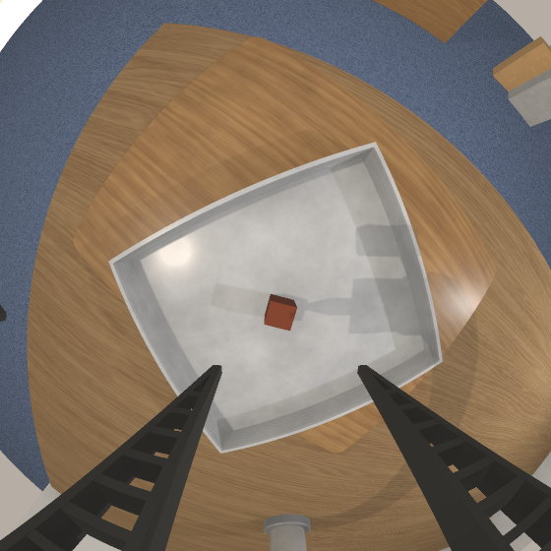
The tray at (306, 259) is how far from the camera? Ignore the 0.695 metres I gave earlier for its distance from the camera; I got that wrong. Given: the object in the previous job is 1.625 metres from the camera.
~0.23 metres.

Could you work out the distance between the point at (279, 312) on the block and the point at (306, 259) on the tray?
~0.059 metres.

